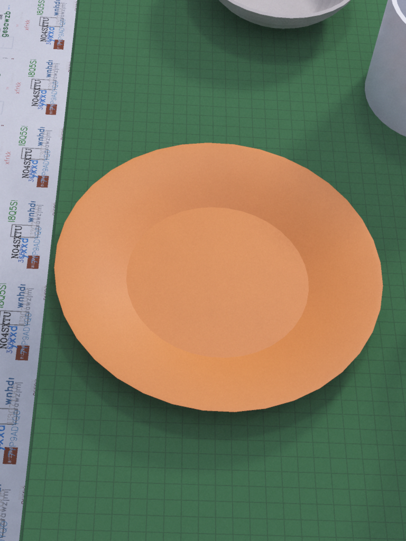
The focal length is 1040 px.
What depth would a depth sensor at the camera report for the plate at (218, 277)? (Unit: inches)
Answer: 23.6 inches.
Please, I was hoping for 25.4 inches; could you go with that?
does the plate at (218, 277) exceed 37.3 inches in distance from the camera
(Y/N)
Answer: N.
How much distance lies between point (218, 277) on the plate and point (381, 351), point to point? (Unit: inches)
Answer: 4 inches.
